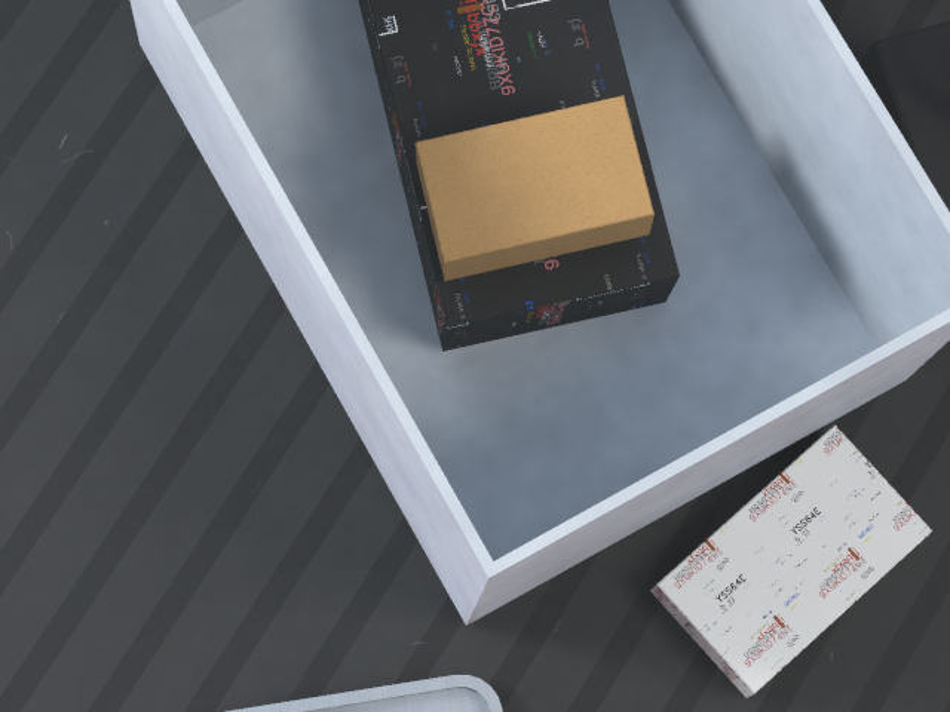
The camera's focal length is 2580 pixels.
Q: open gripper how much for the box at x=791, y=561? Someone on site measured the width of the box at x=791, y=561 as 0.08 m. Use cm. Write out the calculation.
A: Real size = 8.0 cm (from the question)
There's nothing to calculate: the width is 8.0 cm.
